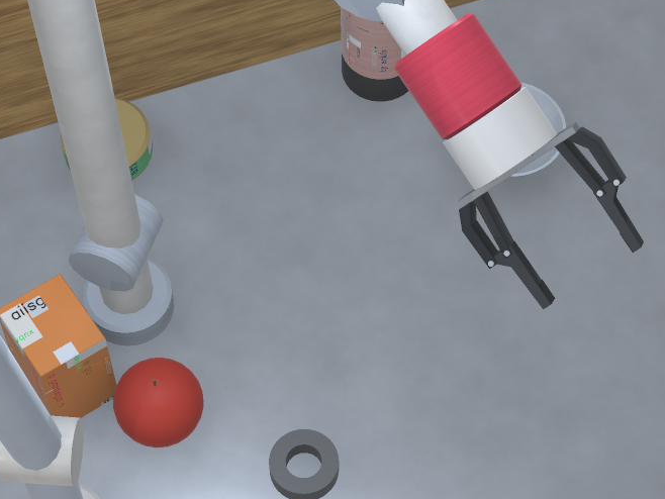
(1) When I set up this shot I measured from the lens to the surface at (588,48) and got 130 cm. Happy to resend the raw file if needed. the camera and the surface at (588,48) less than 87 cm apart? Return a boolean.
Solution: False
